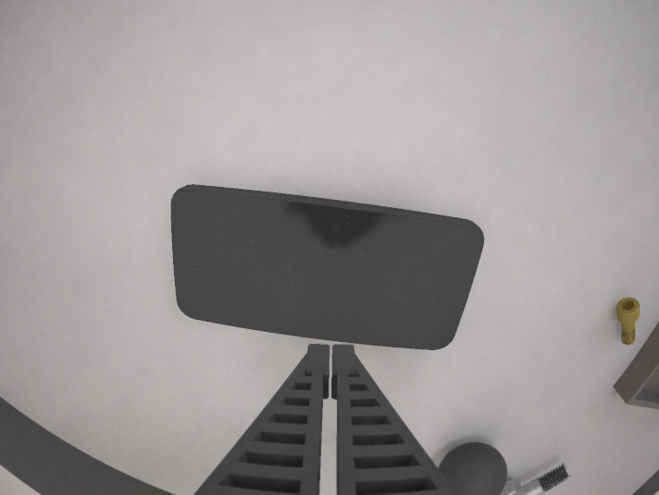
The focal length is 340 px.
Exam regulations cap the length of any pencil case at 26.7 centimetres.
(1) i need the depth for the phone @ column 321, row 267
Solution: 16.6 centimetres
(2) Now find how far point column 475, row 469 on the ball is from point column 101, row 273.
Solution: 28.6 centimetres
